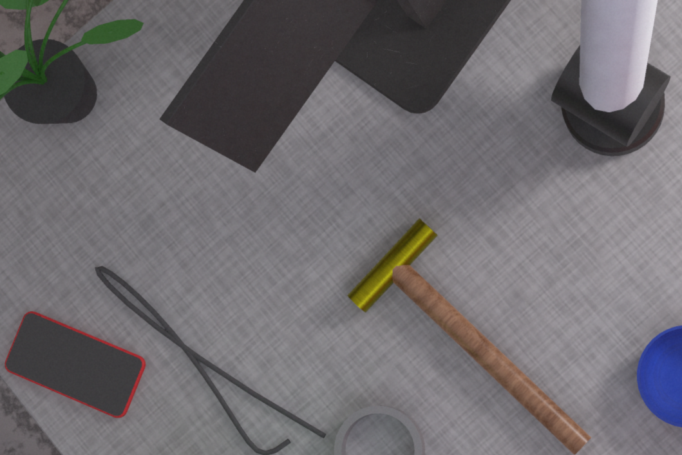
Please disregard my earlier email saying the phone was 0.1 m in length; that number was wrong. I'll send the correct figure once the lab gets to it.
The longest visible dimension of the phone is 0.14 m.
